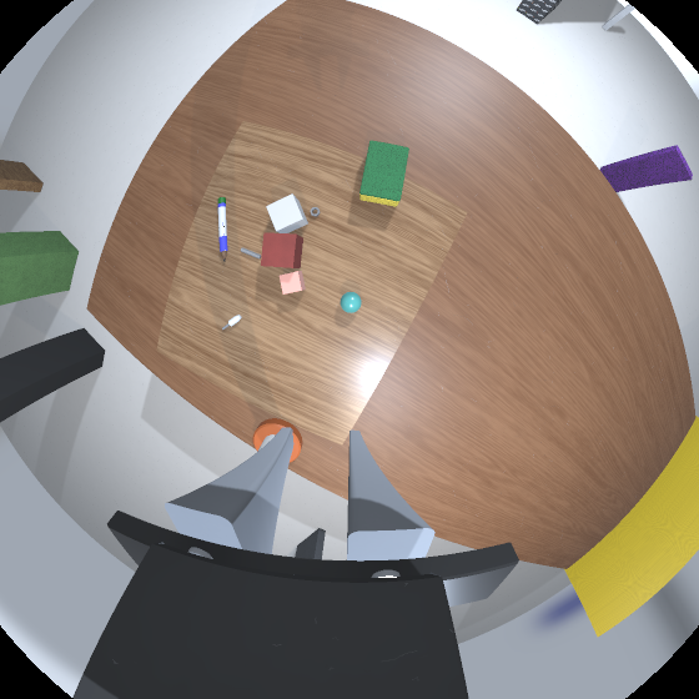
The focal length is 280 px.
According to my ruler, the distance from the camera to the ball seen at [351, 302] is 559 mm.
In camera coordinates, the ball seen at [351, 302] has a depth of 559 mm.
